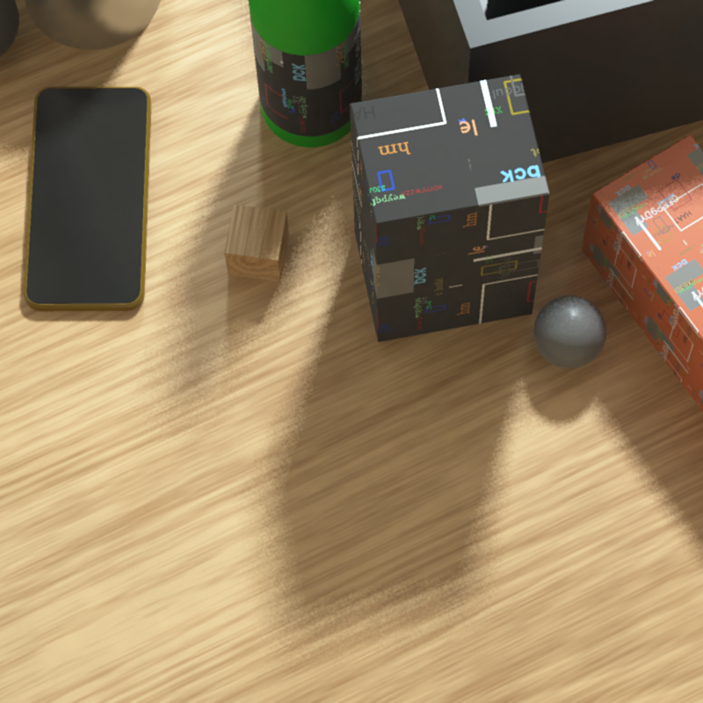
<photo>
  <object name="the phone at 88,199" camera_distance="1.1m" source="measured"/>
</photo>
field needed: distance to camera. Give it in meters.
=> Depth: 1.1m.
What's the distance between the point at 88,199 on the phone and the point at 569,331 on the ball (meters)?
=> I get 0.24m.
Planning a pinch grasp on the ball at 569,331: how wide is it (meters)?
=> 0.03m
